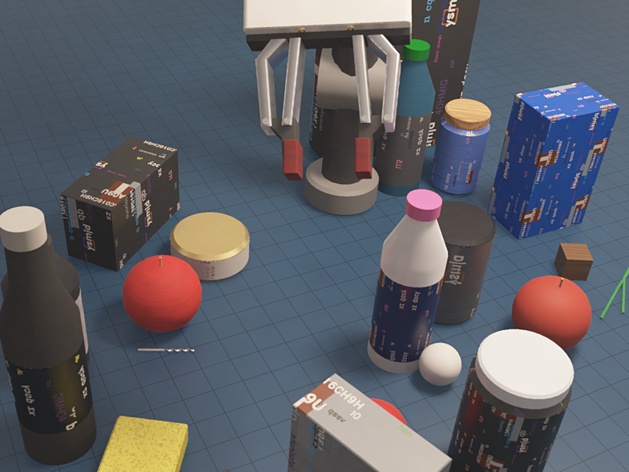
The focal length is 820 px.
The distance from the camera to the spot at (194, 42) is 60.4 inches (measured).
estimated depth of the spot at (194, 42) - 60.4 inches
